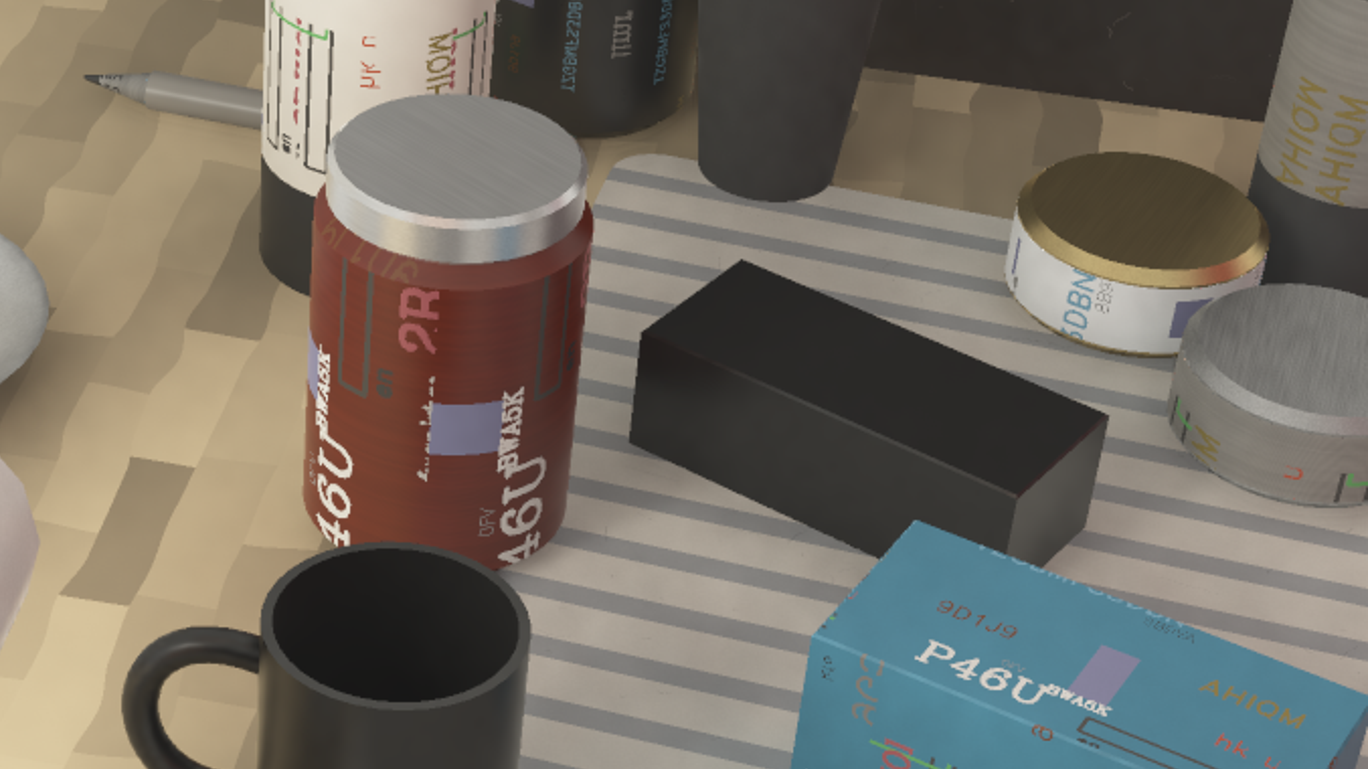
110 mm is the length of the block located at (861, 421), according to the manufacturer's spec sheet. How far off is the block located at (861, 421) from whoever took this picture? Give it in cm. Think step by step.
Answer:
Real size ≈ 11.0 cm, as given
Opposite edges: (640, 336), (1085, 525)
Size in the image = √((1085 − 640)² + (525 − 336)²) = 483 px
Focal length ≈ 3290 px
Depth = focal length × real size ÷ size in the image = 3290 × 11.0 ÷ 483 = 74.9 cm
